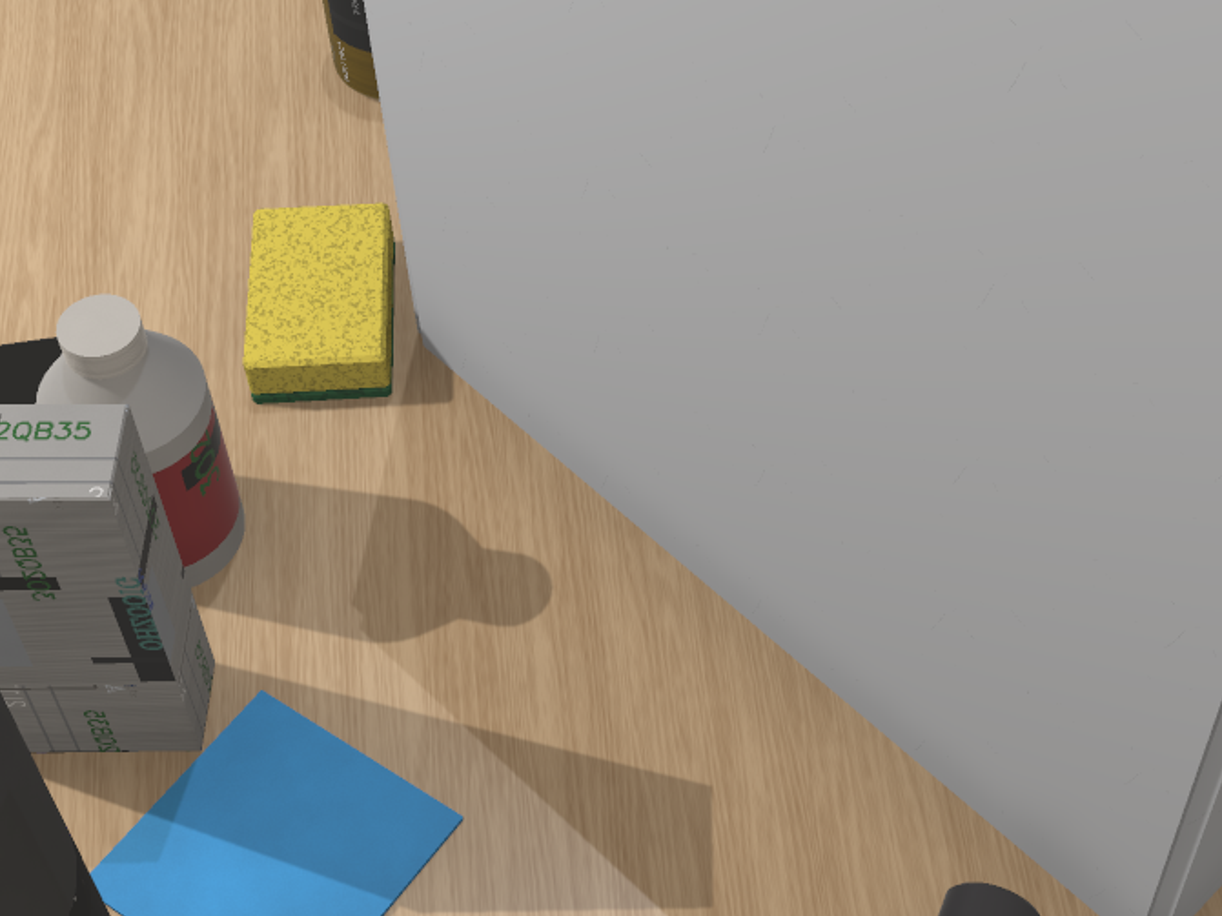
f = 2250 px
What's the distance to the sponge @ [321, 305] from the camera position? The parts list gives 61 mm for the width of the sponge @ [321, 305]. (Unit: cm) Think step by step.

True size: about 6.1 cm (as stated)
Endpoints: (248, 304), (392, 304)
Size in the image = 392 - 248 = 144 px
Distance from the camera = focal length * true size / size in the image = 2250 * 6.1 / 144 = 95.3 cm
